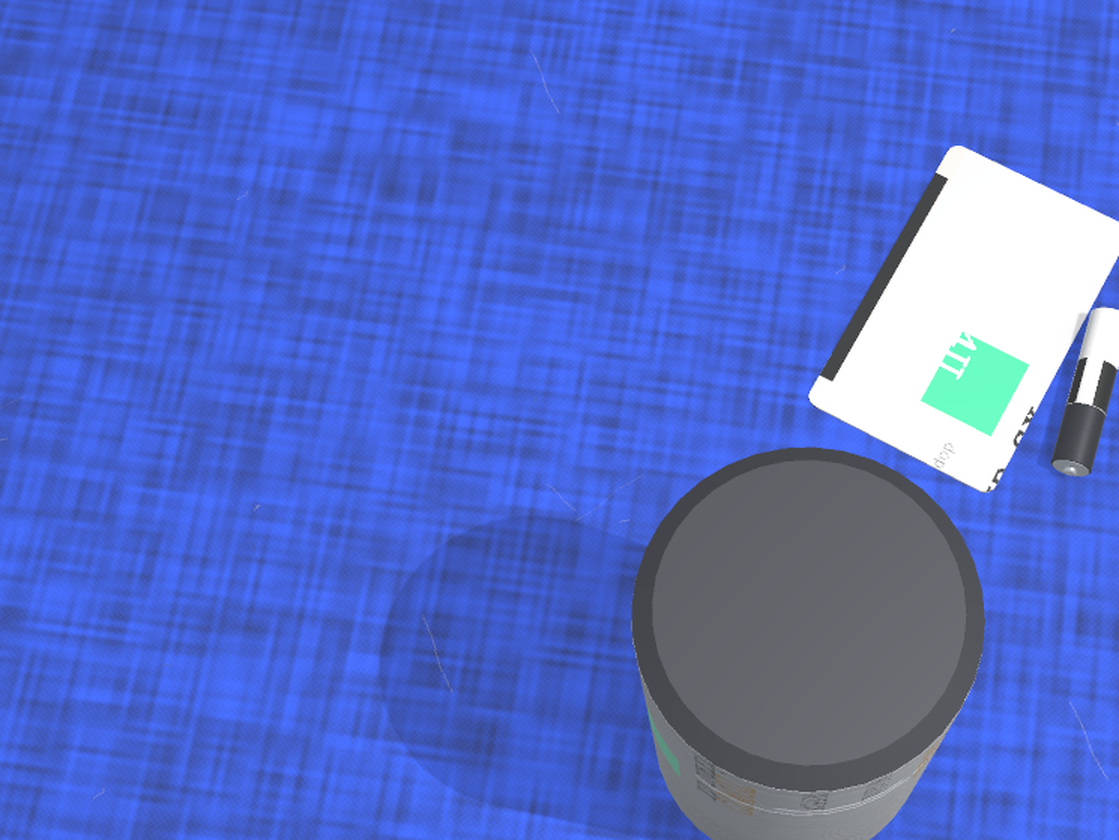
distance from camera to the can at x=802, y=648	13.5 in
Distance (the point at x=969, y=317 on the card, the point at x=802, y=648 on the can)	6.9 in
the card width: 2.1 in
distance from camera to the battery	18.8 in
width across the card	2.1 in
